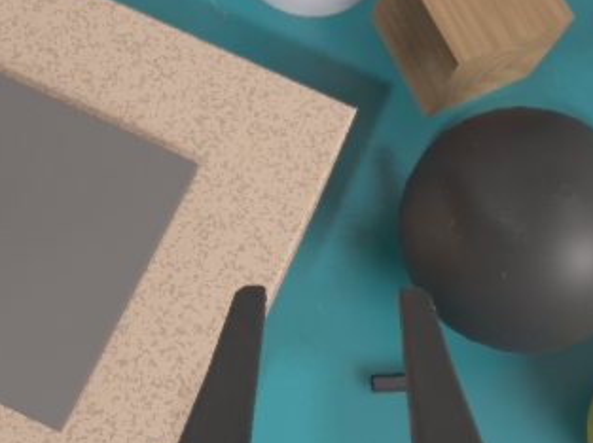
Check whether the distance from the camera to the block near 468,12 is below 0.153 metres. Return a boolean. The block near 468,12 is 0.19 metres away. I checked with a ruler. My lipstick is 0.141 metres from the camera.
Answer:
False.
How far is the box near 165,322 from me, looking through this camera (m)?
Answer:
0.138 metres.
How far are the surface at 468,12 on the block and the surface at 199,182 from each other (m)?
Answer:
0.079 metres.
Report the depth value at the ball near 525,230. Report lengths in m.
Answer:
0.159 metres.
